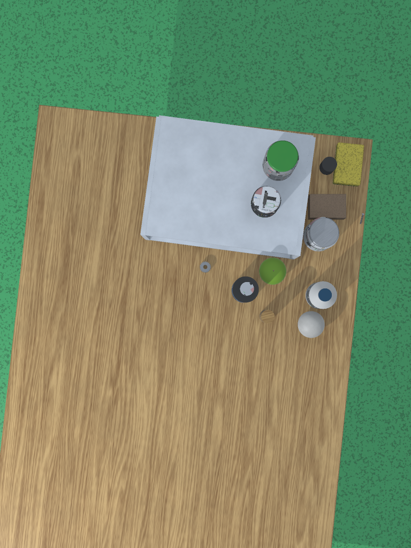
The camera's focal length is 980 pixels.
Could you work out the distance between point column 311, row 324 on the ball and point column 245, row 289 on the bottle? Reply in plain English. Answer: The 3D distance between point column 311, row 324 on the ball and point column 245, row 289 on the bottle comes to 0.24 m.
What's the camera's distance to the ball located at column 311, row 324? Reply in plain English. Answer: Measured from the camera, the ball located at column 311, row 324 is 2.31 m away.
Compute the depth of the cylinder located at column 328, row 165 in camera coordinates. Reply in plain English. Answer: Measured from the camera, the cylinder located at column 328, row 165 is 2.33 m away.
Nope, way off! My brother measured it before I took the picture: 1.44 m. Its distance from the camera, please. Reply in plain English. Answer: The camera depth at the cylinder located at column 328, row 165 is 1.44 m.
